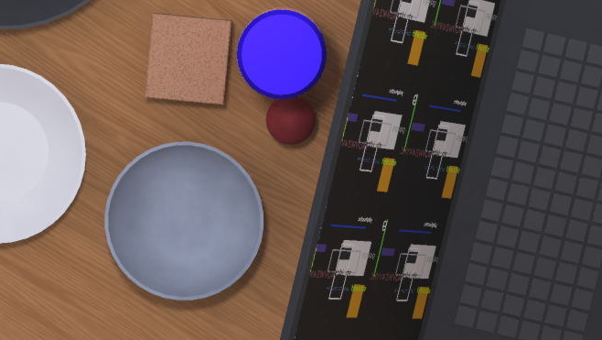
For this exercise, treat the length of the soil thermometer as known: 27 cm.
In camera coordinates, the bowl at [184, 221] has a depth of 207 cm.
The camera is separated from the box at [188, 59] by 203 cm.
